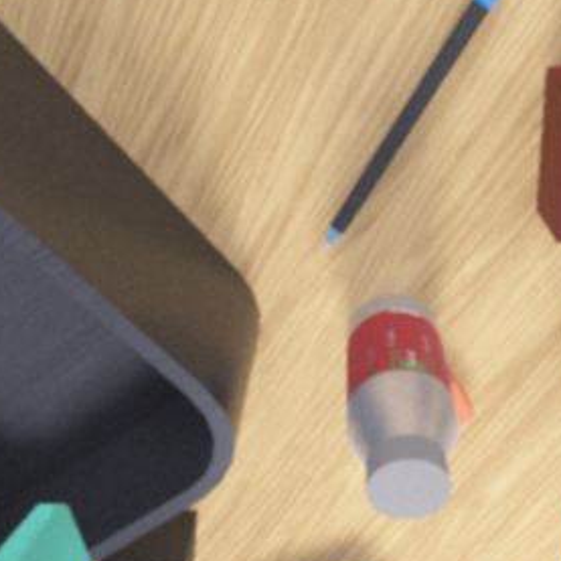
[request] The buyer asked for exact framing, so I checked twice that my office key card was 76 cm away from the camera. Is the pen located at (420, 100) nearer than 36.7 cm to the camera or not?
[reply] yep
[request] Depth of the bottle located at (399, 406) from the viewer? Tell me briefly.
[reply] Seen from the camera, the bottle located at (399, 406) lies at a depth of 22.6 cm.
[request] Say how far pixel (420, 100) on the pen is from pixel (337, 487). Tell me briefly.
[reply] Pixel (420, 100) on the pen and pixel (337, 487) are 21.3 cm apart.
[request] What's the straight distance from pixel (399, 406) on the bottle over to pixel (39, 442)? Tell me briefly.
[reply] The Euclidean distance from pixel (399, 406) on the bottle to pixel (39, 442) measures 21.3 cm.
